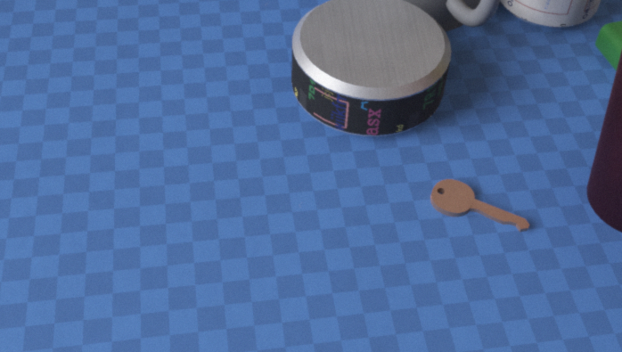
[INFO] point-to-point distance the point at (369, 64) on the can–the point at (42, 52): 190 mm
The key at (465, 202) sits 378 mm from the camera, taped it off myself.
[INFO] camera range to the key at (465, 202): 378 mm
